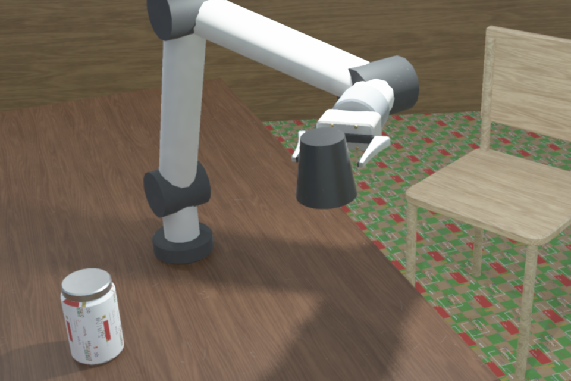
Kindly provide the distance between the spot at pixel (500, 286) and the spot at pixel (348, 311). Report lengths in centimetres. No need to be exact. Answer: My estimate is 151 cm.
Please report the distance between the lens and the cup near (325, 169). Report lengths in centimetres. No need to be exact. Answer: 105 cm from the camera.
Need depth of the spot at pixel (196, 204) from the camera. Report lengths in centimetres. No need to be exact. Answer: Around 155 cm.
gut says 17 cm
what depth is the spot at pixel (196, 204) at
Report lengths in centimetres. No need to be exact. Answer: The depth is 155 cm.
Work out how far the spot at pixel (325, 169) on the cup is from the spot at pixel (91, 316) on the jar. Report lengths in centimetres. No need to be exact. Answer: It comes to 45 cm.
